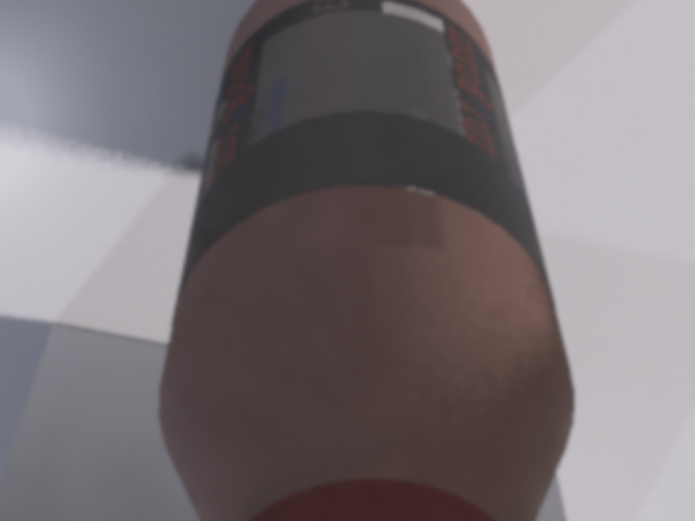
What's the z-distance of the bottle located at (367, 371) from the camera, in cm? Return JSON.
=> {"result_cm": 11.8}
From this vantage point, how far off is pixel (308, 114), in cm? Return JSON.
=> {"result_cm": 15.3}
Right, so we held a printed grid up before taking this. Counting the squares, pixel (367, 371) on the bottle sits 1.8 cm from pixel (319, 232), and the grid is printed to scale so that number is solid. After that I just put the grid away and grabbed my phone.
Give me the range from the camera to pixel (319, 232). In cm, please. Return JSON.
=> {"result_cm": 12.7}
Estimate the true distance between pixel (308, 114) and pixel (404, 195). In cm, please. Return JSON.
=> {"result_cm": 2.3}
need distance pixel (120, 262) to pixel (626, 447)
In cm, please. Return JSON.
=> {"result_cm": 11.1}
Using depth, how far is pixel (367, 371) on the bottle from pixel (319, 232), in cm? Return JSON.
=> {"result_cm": 1.8}
